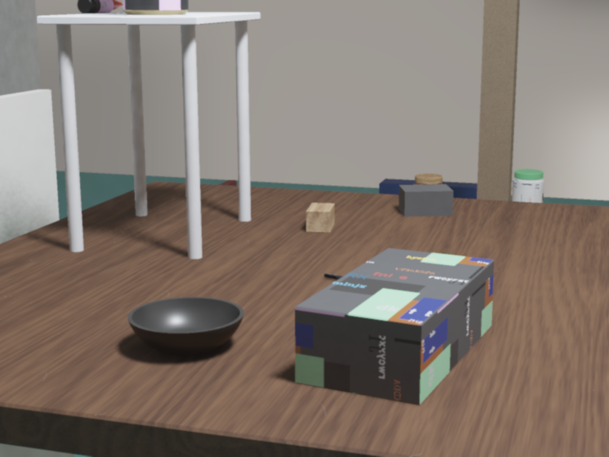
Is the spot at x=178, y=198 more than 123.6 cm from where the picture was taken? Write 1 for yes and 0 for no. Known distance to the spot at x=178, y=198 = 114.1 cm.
0
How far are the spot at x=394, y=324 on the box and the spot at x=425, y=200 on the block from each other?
Around 49.4 cm
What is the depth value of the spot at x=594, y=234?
Around 96 cm
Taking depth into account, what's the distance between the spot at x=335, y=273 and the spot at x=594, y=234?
Around 29 cm
